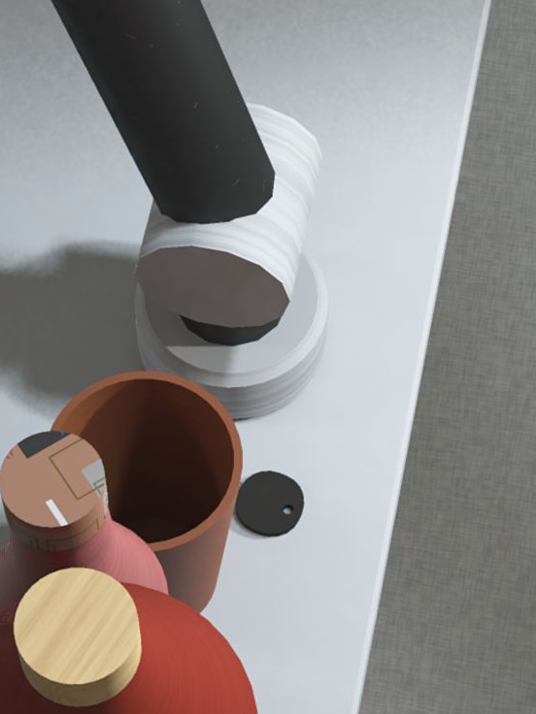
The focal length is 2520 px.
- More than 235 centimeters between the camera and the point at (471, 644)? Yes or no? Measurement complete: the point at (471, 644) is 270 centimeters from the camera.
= Yes
